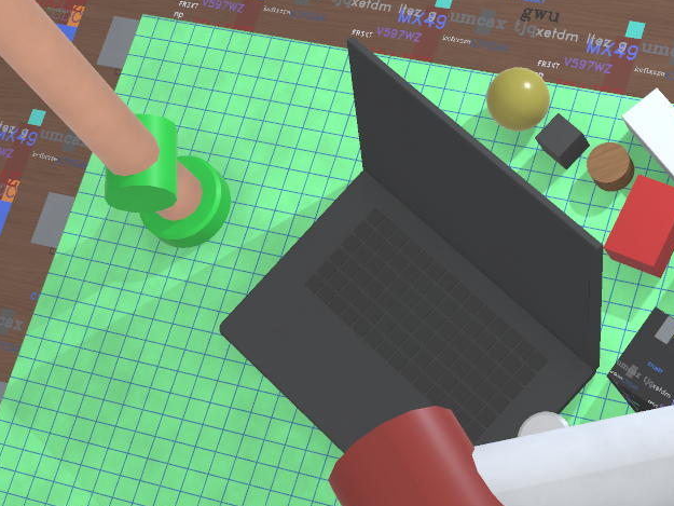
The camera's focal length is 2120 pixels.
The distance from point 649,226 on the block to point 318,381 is 0.38 m.
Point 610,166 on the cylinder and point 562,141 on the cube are 0.06 m apart.
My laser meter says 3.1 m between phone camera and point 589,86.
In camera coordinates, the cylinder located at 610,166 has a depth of 2.16 m.
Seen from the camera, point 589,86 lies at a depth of 3.1 m.
